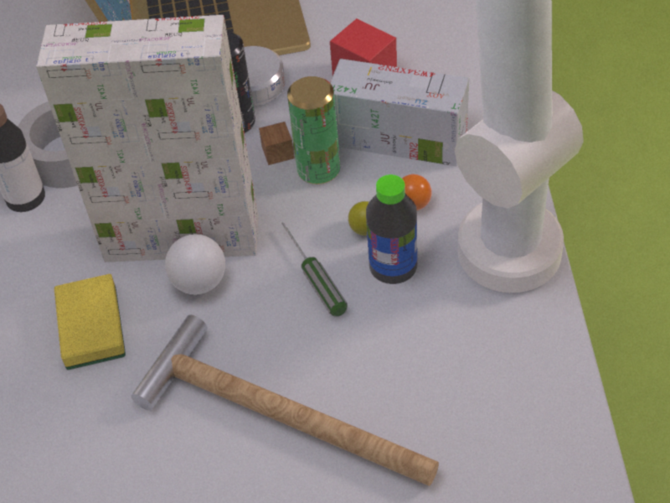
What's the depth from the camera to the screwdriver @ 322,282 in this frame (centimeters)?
125.3 cm
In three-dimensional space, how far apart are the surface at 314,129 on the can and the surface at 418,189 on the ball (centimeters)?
13.7 cm
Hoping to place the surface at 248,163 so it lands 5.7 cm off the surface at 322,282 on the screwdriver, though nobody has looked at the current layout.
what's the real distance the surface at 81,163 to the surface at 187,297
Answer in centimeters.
19.8 cm
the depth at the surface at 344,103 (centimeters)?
134.5 cm
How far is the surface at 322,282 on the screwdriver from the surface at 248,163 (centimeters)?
15.7 cm
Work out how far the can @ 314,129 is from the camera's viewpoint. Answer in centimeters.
129.4 cm
